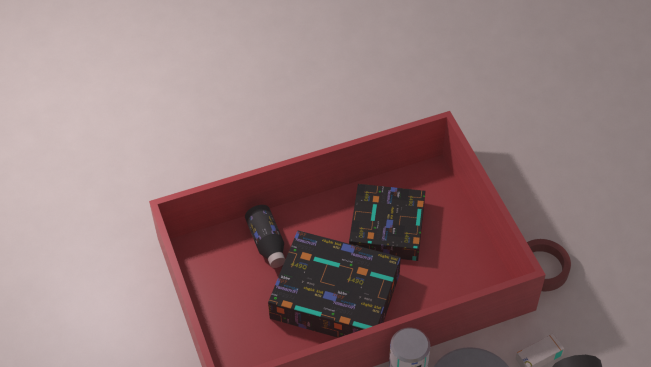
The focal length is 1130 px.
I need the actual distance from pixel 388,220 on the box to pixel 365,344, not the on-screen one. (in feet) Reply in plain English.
From pixel 388,220 on the box to pixel 365,344 it is 1 foot.
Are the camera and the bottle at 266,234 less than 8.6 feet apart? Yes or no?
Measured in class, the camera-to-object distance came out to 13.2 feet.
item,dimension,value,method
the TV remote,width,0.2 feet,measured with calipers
no
